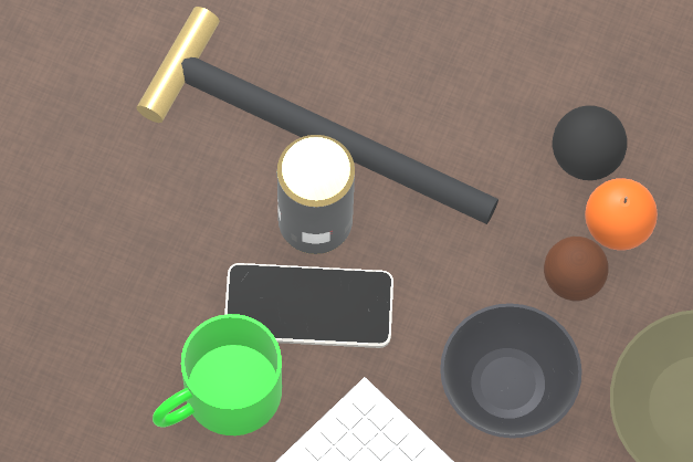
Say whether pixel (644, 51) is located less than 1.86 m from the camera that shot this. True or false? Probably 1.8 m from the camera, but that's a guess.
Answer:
false
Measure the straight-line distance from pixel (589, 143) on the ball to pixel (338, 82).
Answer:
0.24 m
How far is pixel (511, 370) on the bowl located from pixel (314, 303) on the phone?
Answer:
0.18 m
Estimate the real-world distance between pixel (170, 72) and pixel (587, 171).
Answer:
0.38 m
